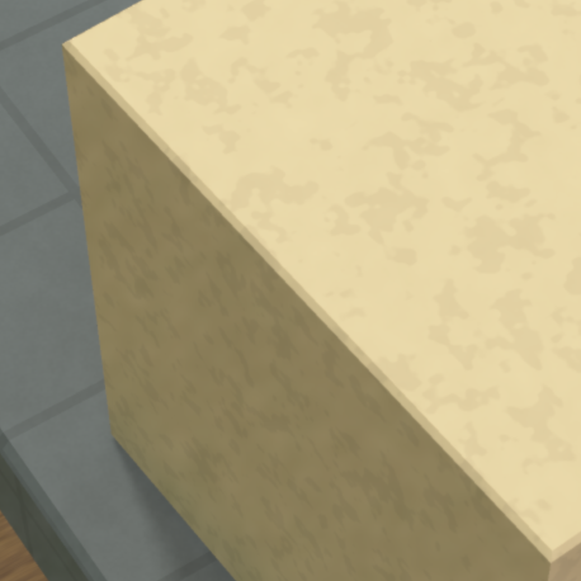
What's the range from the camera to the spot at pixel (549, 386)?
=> 28.7 centimetres
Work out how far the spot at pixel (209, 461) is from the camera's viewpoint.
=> 36 centimetres
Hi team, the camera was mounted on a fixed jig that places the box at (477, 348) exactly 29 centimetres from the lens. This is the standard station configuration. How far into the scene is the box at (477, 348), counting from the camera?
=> 29 centimetres
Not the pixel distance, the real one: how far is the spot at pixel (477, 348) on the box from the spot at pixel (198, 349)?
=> 6 centimetres
